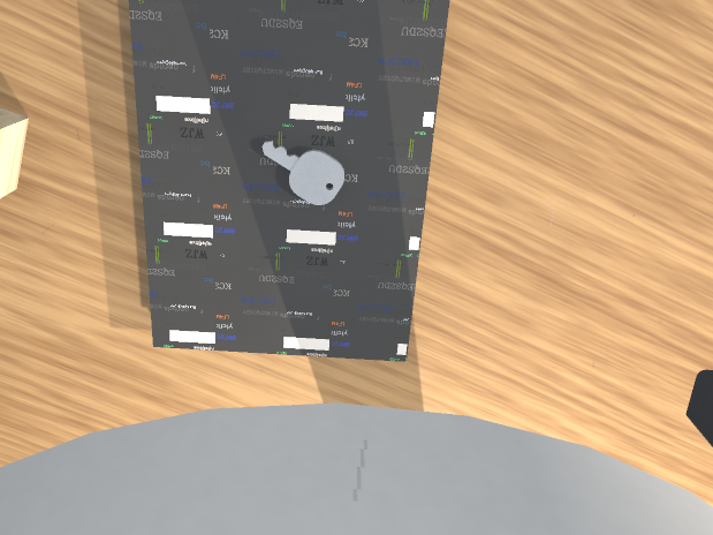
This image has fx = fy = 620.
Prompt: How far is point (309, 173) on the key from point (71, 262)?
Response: 157 mm

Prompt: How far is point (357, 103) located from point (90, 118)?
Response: 145 mm

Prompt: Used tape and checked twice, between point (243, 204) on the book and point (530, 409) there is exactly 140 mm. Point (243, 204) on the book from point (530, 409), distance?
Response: 140 mm

